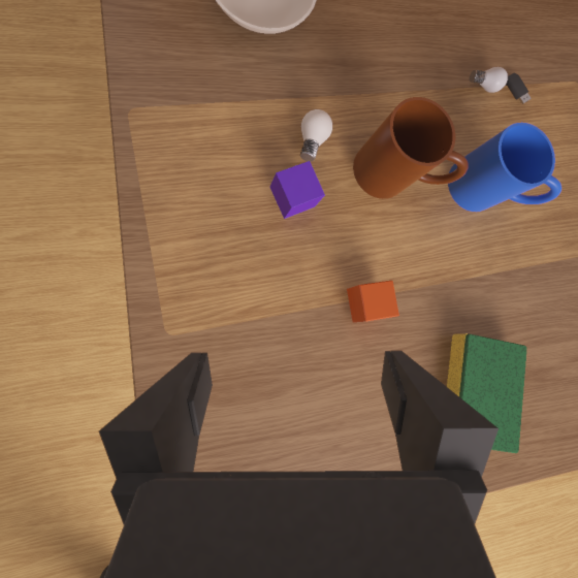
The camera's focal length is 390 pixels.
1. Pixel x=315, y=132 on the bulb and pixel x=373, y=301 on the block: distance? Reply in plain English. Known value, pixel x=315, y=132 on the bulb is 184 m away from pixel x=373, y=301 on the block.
It looks closer to 184 millimetres, so I'd double-check that 184 m.
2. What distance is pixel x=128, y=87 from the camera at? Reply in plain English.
It's about 394 millimetres away.
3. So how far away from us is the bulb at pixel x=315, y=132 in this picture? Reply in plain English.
The camera is 402 millimetres from the bulb at pixel x=315, y=132.
